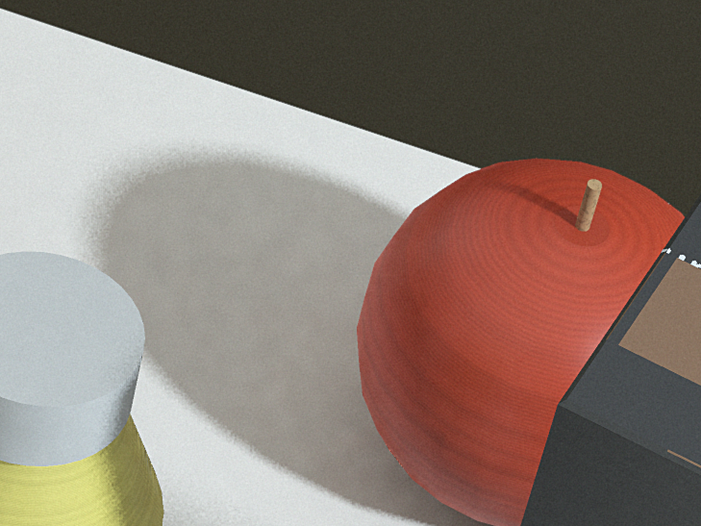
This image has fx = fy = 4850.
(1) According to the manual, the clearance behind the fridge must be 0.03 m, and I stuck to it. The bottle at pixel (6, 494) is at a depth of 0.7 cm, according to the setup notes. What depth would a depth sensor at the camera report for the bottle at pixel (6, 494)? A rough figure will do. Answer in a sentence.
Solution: I think there's been a mix-up: it looks like 0.7 m, not 0.7 cm.
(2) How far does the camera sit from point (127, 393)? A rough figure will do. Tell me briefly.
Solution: Depth: 0.7 m.
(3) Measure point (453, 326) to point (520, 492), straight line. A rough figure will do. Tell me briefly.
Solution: Around 0.03 m, point to point.
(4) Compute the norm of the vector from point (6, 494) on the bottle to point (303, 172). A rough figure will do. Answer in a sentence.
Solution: It's about 0.21 m.
